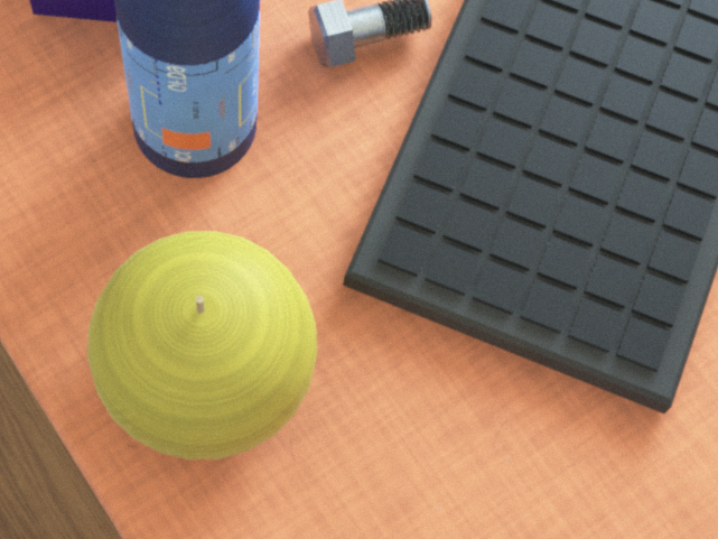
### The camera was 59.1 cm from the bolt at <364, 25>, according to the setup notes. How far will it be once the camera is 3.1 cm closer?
56 cm.

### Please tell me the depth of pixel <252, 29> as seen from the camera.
50.5 cm.

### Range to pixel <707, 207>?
57.6 cm.

